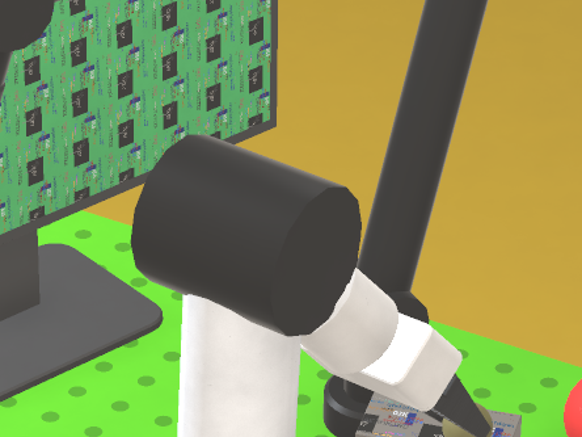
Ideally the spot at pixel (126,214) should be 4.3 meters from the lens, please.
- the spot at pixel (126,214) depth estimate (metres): 4.6
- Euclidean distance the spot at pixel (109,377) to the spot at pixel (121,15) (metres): 0.3
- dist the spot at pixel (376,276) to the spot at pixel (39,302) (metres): 0.4
